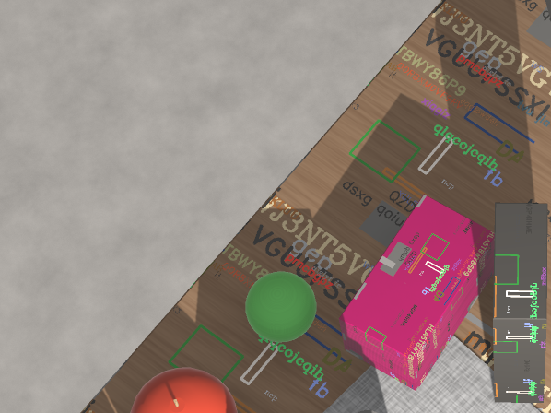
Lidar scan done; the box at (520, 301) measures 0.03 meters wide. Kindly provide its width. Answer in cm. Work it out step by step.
Real size = 3.0 cm (from the question)
No estimate is needed, so the answer is 3.0 cm.
